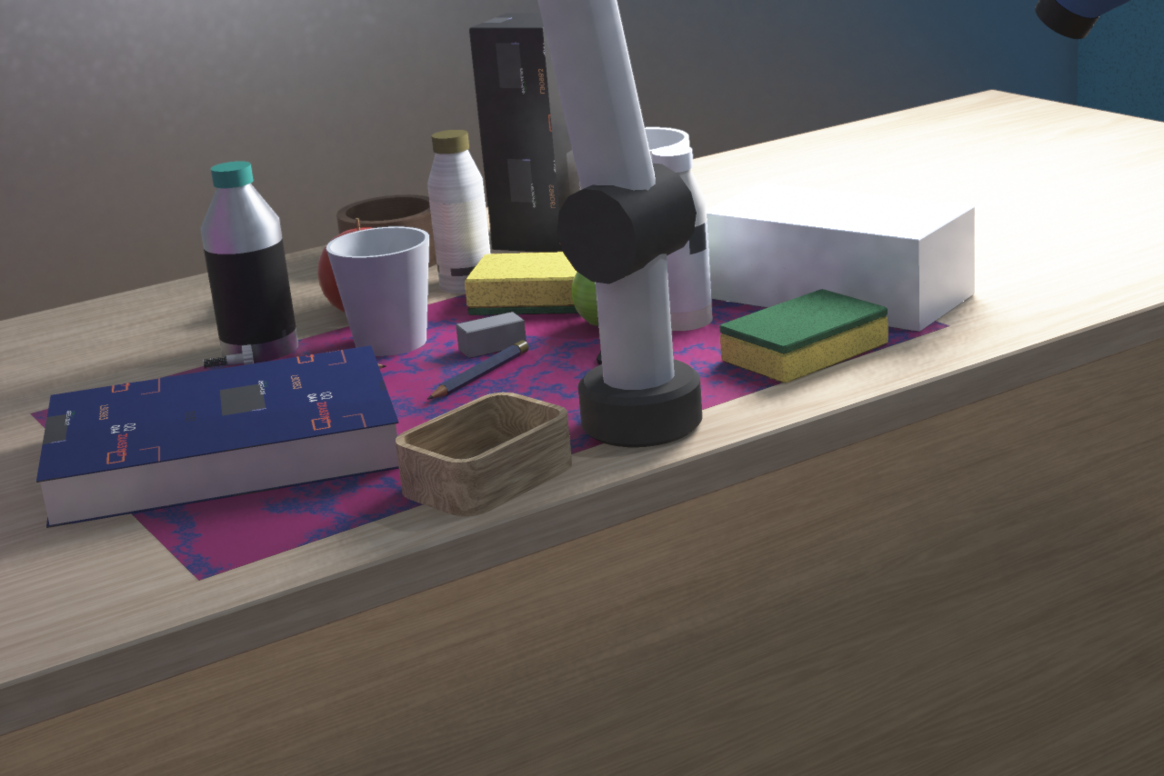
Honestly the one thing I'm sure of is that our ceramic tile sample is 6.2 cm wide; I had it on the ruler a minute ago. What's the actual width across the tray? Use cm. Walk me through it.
Depth ≈ 104.6 cm
Edges: (402, 491), (566, 416)
Size in the image = √((566 − 402)² + (491 − 416)²) = 180 px
Focal length ≈ 1690 px
True size = depth × size in the image / focal length = 104.6 × 180 / 1690 = 11.1 cm
